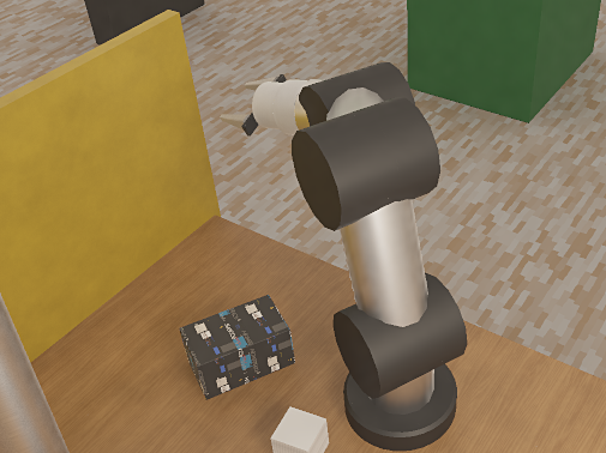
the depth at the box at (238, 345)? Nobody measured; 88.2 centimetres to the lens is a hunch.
95.2 centimetres from the camera.
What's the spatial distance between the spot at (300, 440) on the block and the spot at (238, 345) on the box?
15.2 centimetres
